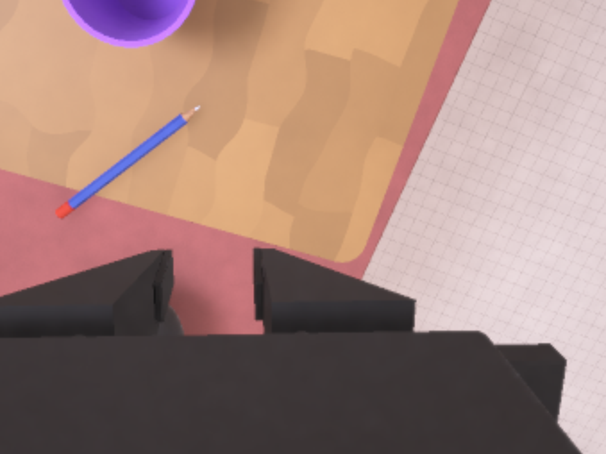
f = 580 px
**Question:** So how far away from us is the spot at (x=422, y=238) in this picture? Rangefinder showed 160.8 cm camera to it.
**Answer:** Based on your figure, 160.8 cm.

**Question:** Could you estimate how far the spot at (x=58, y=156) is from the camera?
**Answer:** Depth: 48.3 cm.

